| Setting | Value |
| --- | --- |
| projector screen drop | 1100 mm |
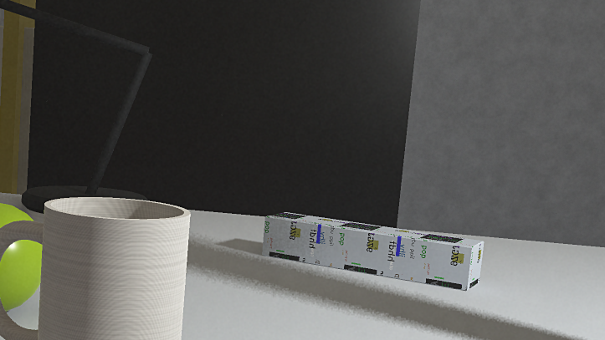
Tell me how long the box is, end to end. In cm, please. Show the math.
Distance from the camera ≈ 82.3 cm
Edge pixels: (263, 234), (480, 266)
Apparent size = √((480 - 263)² + (266 - 234)²) = 219 px
Focal length ≈ 940 px
Real size = distance from the camera · apparent size / focal length = 82.3 · 219 / 940 = 19.2 cm
